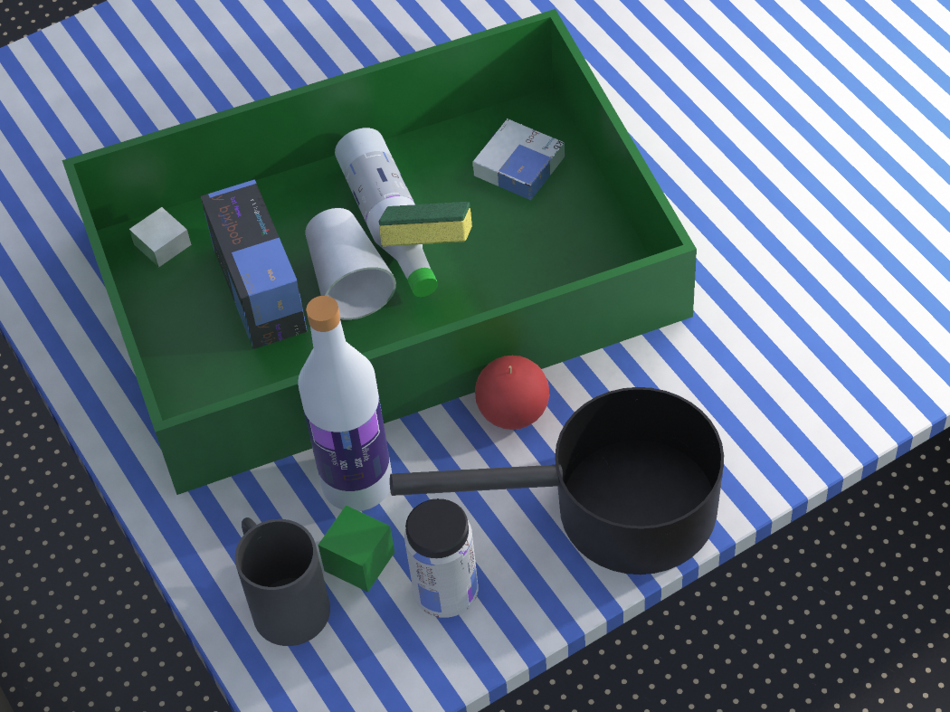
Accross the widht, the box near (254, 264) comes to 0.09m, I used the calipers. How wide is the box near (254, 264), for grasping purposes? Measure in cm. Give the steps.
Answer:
Actual size ≈ 9.0 cm (as stated)
No estimate is needed, so the answer is 9.0 cm.
